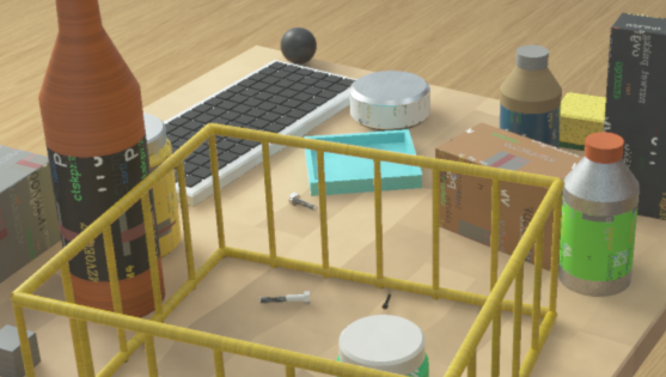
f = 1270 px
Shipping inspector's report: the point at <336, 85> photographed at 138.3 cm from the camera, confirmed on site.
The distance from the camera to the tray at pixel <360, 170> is 123.5 cm.
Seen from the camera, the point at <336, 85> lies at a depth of 138.3 cm.
